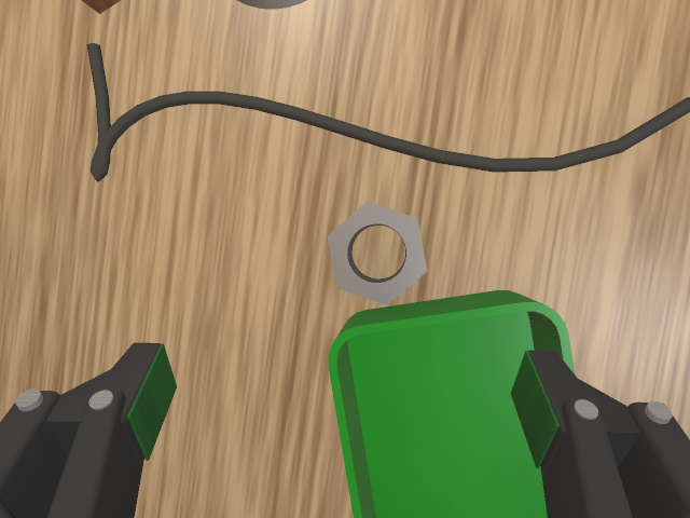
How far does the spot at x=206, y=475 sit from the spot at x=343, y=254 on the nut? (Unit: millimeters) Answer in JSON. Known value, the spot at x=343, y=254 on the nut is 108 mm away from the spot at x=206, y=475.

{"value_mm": 108}

